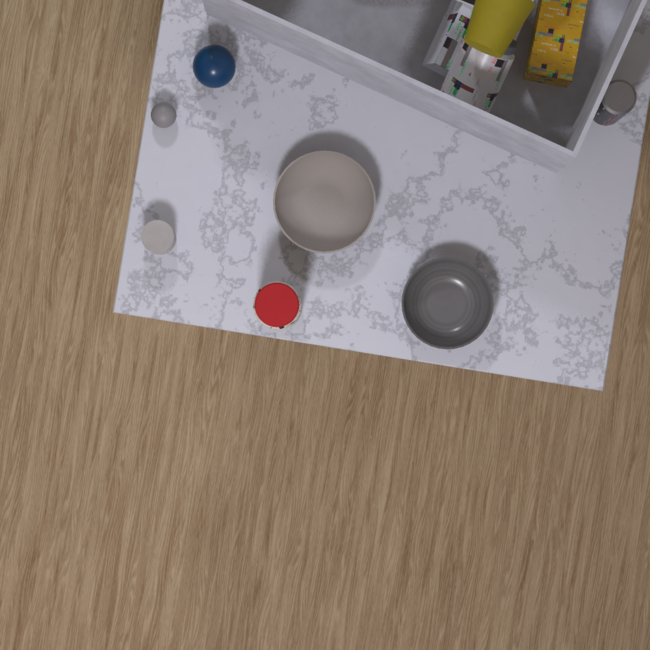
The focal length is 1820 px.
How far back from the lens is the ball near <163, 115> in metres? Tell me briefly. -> 2.8 m, roughly.
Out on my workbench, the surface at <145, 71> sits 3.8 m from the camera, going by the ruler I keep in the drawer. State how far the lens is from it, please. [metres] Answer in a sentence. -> The stated value is 3.8 m.
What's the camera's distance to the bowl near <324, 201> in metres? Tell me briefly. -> 2.86 m.
